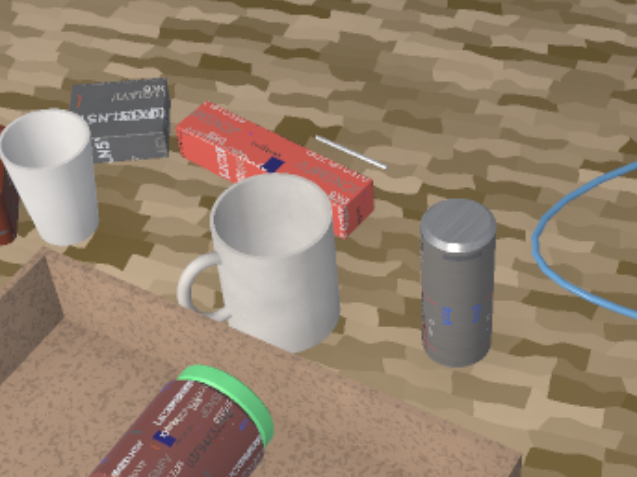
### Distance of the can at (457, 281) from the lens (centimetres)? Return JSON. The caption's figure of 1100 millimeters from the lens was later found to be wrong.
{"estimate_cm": 93.2}

